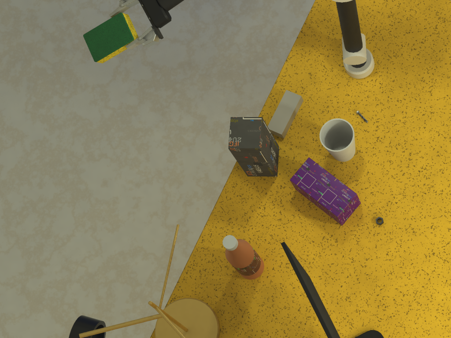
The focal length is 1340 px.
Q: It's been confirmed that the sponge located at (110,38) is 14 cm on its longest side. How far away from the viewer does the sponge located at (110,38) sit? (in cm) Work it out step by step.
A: True size: about 14.0 cm (your figure)
Endpoints: (90, 50), (133, 25)
Size in the image = sqrt((133 - 90)^2 + (50 - 25)^2) = 50 px
Depth = focal length * true size / size in the image = 1340 * 14.0 / 50 = 375.2 cm
